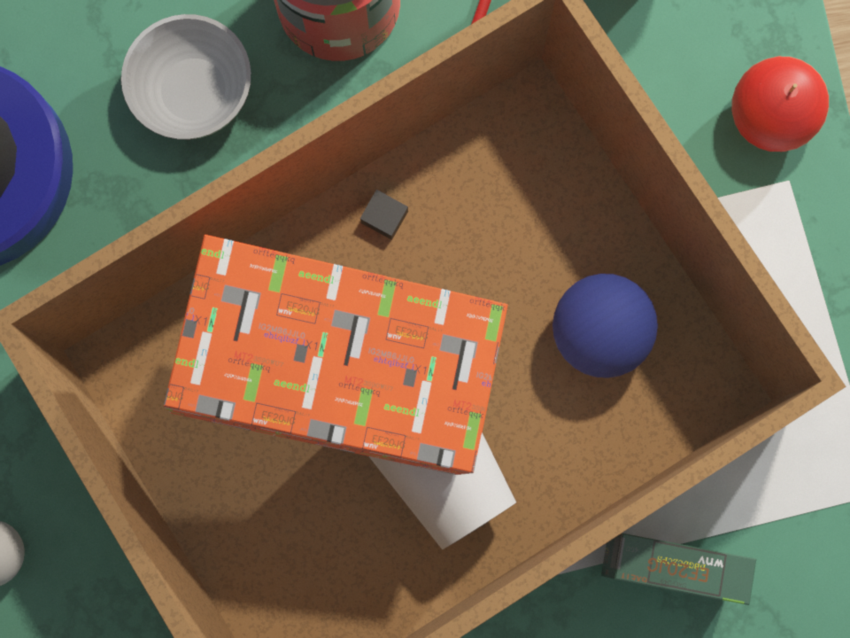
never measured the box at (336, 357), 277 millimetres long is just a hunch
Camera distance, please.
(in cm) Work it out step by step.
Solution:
True size ≈ 17.5 cm
Opposite edges: (183, 323), (489, 391)
Apparent size = √((489 - 183)² + (391 - 323)²) = 313 px
Focal length ≈ 1370 px
Depth = focal length × true size / apparent size = 1370 × 17.5 / 313 = 76.6 cm
